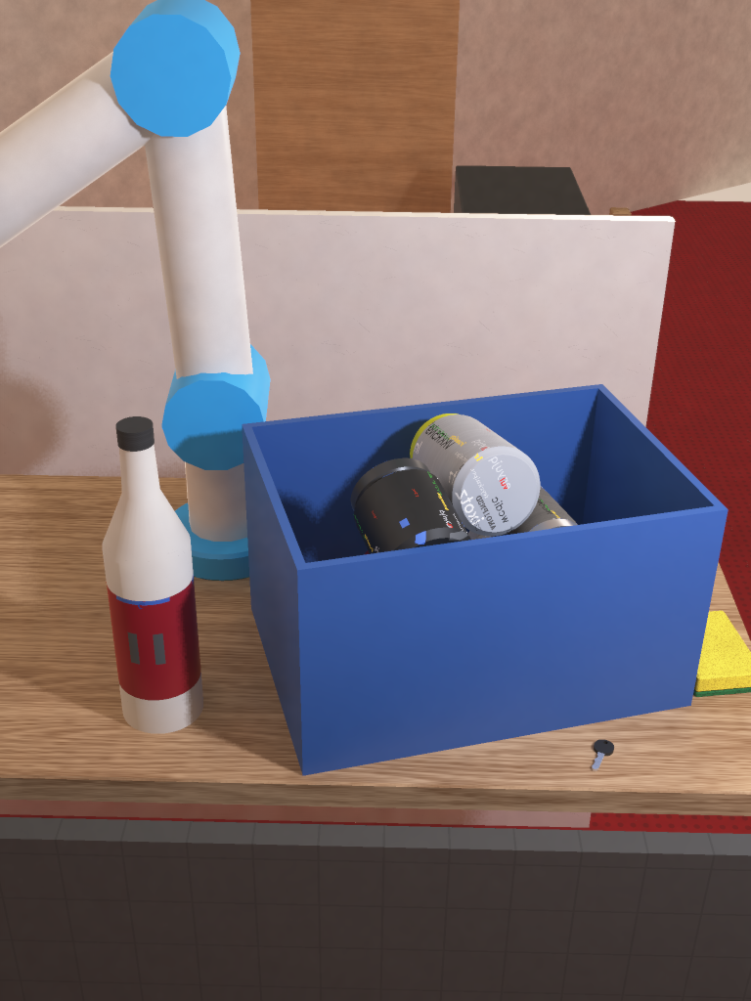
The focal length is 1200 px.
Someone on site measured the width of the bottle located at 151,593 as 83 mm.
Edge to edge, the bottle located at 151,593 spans 83 mm.
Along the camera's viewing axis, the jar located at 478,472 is 1192 mm out.
